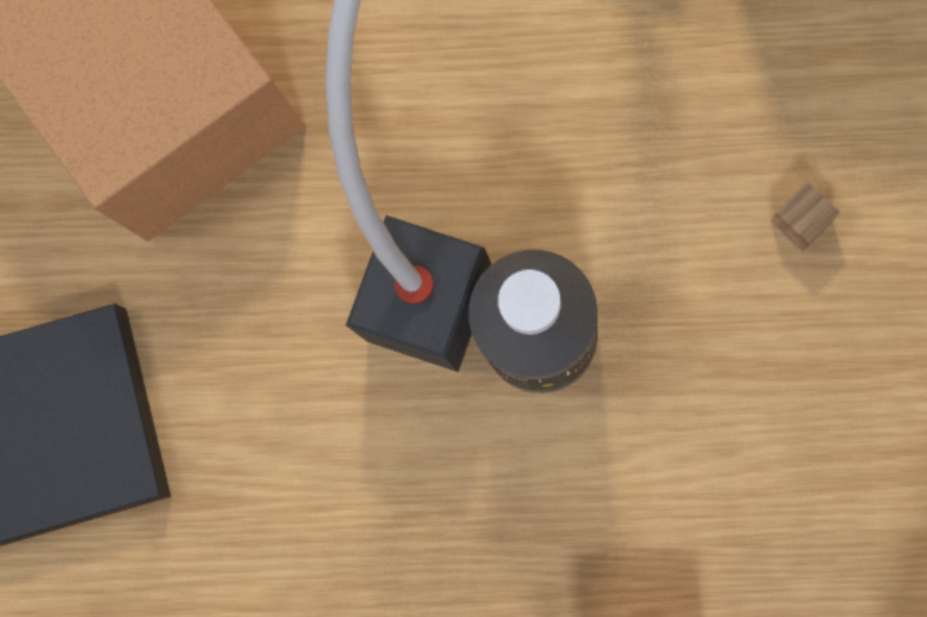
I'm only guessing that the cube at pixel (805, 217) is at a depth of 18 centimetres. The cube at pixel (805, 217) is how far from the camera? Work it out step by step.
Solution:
Actual span ~ 3.0 cm
Endpoints: (786, 235), (822, 197)
Span in pixels = sqrt((822 - 786)**2 + (235 - 197)**2) = 52 px
Focal length ~ 1410 px
Distance = focal length * actual span / span in pixels = 1410 * 3.0 / 52 = 81.3 cm
